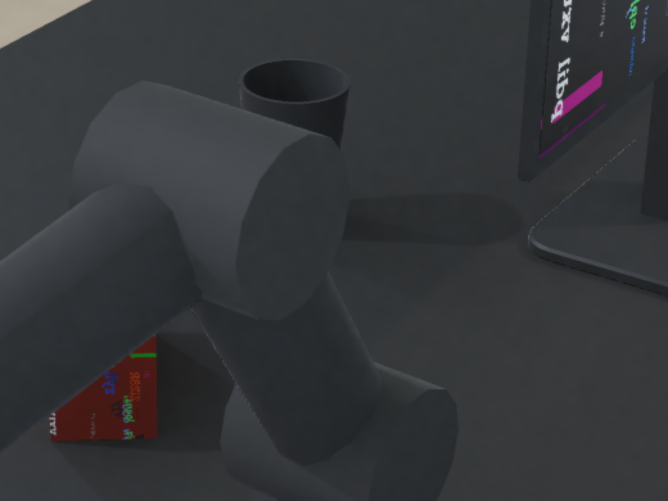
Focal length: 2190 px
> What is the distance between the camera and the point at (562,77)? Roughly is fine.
124 centimeters
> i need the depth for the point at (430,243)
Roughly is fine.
149 centimeters
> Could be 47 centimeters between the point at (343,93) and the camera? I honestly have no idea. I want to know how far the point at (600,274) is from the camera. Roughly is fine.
146 centimeters
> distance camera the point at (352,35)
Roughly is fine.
181 centimeters
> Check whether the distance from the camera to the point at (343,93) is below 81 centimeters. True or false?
false
